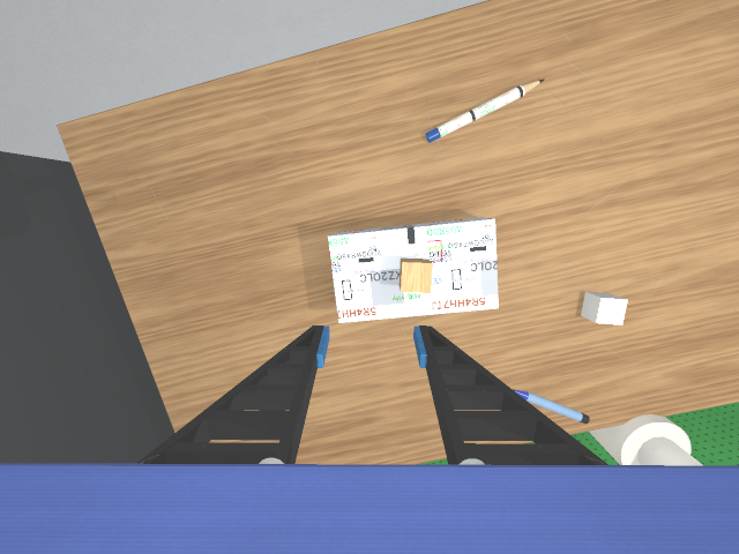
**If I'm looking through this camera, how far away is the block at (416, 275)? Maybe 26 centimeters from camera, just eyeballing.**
35 centimeters

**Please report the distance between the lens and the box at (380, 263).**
37.9 centimeters

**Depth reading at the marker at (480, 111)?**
39.2 centimeters

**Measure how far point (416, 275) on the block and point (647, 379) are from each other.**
36.4 centimeters

